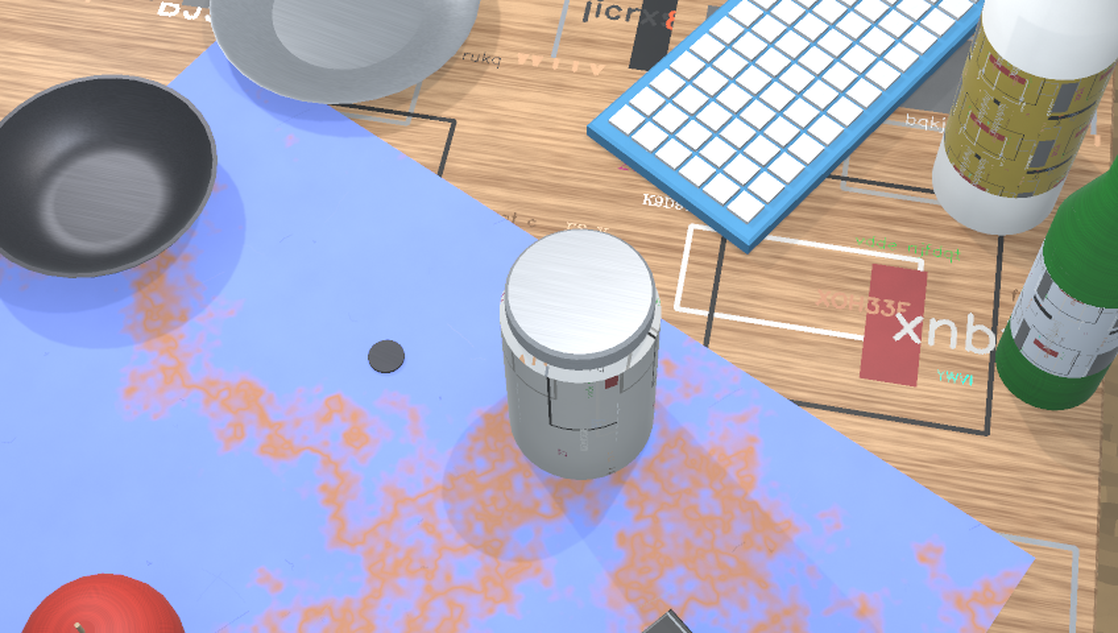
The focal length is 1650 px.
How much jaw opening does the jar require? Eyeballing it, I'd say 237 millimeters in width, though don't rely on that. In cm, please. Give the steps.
Depth ≈ 82.5 cm
Opposite edges: (502, 354), (657, 354)
Size in pixels = 657 - 502 = 155 px
Actual size = depth · size in pixels / focal length = 82.5 · 155 / 1650 = 7.8 cm
